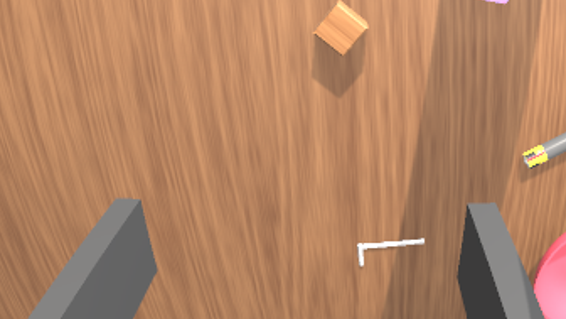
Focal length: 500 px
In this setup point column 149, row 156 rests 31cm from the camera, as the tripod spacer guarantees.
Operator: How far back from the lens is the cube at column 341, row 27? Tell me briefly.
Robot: The camera is 24.2cm from the cube at column 341, row 27.
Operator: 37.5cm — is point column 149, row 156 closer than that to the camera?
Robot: Yes.
